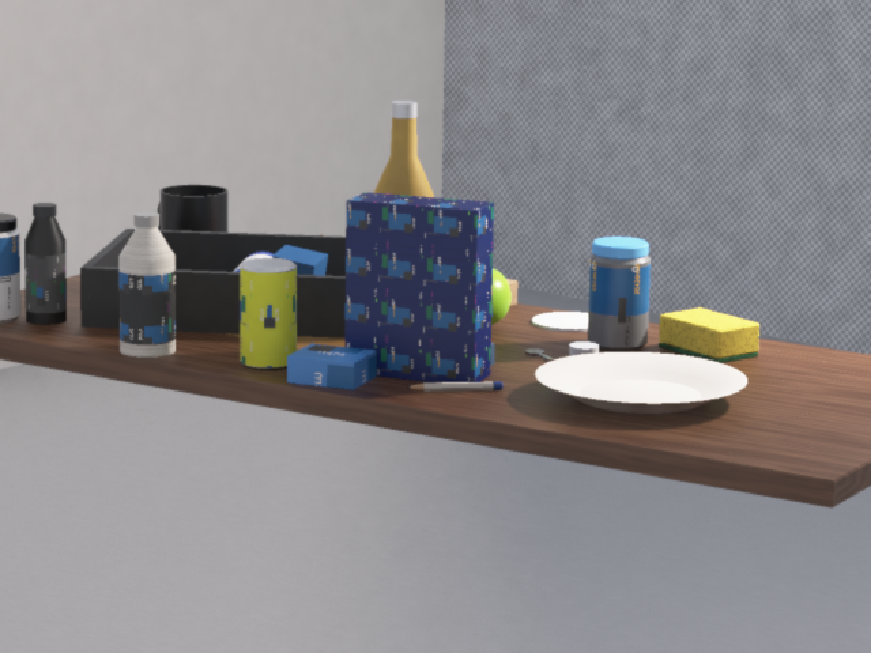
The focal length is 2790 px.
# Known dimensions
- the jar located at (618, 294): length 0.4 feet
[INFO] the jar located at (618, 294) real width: 0.2 feet
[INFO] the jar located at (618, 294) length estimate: 0.4 feet
